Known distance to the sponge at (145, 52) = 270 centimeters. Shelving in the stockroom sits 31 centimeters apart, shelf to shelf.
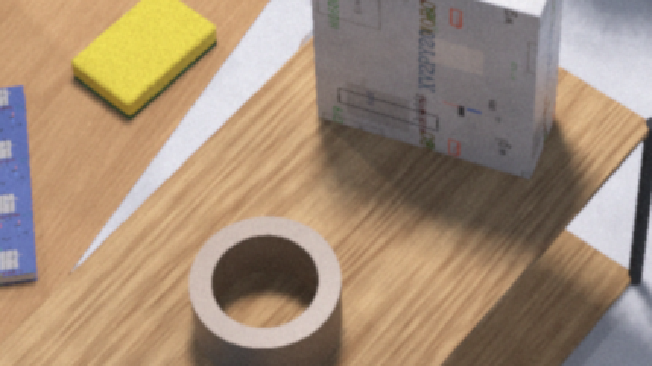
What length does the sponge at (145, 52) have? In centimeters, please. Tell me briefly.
15 centimeters end to end.

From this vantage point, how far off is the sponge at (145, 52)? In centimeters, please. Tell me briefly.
Based on your figure, 270 centimeters.

